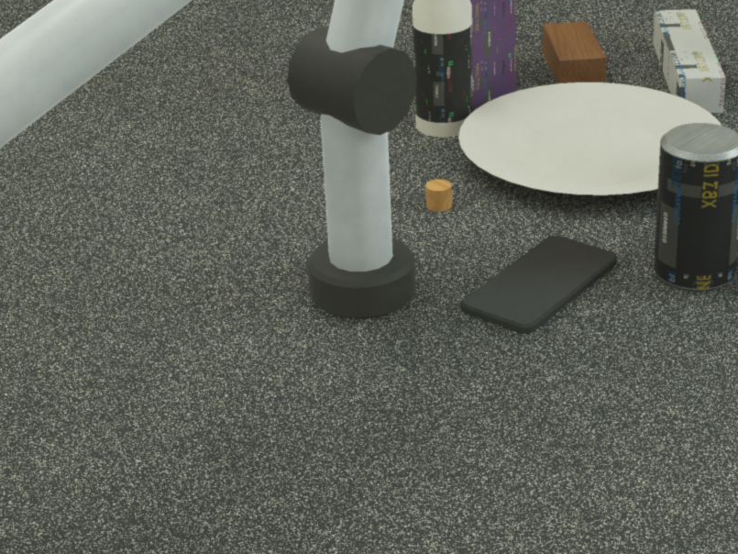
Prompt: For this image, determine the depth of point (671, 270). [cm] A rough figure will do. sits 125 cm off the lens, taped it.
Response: 125 cm.

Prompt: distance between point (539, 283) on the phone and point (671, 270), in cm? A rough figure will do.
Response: 11 cm.

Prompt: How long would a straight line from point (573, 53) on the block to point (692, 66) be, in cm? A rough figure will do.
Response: 13 cm.

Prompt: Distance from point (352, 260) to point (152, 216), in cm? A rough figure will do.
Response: 26 cm.

